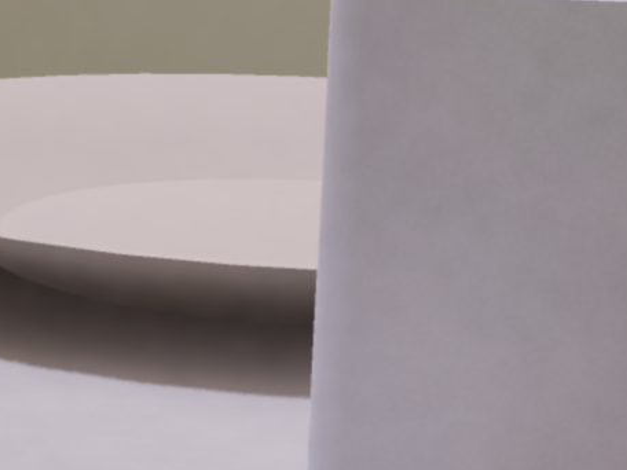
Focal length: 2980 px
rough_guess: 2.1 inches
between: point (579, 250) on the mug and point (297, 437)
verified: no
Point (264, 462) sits 20.5 inches from the camera.
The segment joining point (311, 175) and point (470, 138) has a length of 12.7 inches.
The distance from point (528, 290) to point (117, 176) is 12.3 inches.
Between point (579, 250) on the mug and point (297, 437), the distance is 3.8 inches.
